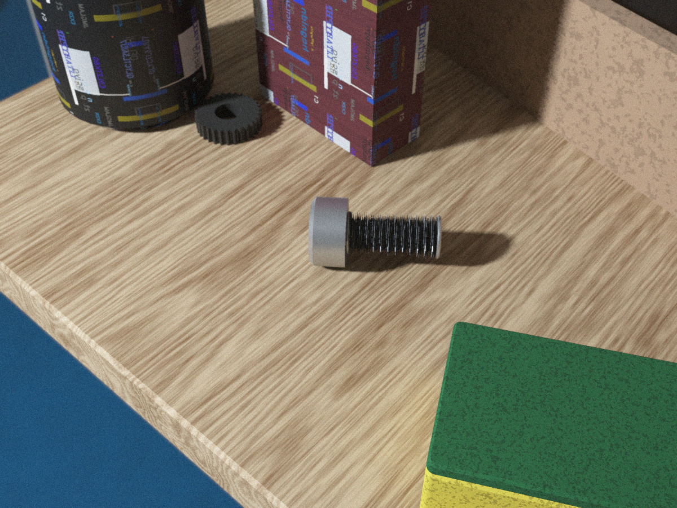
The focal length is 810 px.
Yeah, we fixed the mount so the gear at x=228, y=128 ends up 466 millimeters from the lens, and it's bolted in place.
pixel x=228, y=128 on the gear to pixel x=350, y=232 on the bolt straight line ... 121 millimeters
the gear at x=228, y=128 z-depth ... 466 millimeters
